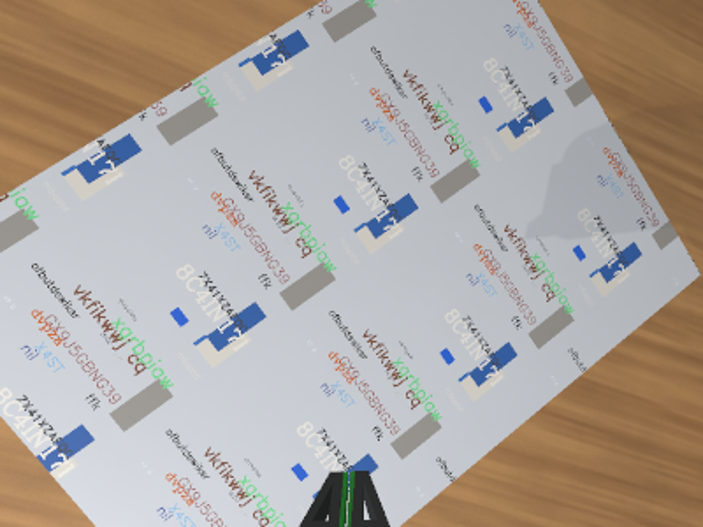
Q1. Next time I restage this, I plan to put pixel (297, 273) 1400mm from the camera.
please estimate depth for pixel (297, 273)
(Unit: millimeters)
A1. 287mm

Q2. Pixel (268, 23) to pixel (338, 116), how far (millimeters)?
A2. 48mm

